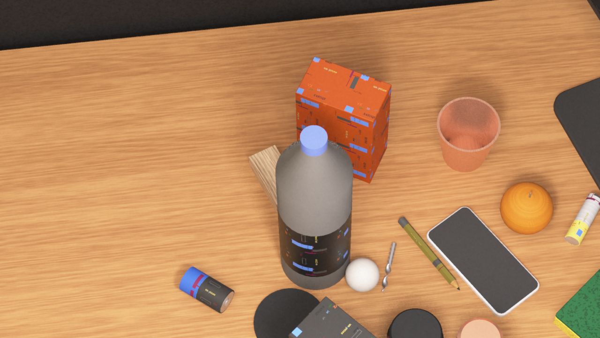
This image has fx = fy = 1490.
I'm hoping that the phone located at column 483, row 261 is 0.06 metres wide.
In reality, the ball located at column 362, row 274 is 0.04 metres wide.
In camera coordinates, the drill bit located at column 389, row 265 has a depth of 1.88 metres.
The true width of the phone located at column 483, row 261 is 0.07 metres.
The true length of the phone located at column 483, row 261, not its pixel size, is 0.15 metres.
